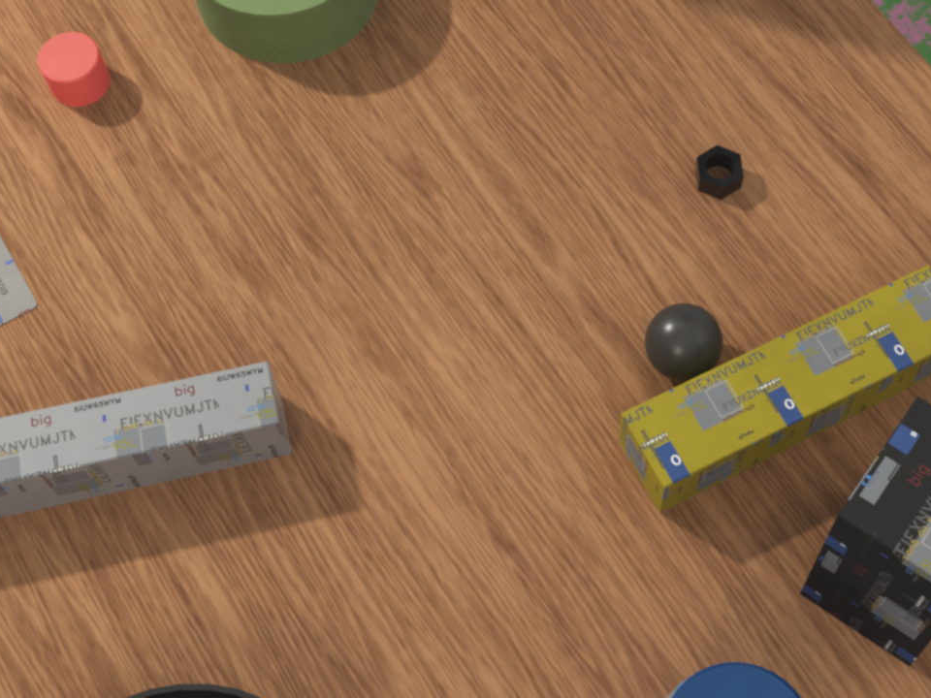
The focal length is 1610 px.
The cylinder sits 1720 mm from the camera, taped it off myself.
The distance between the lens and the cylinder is 1720 mm.
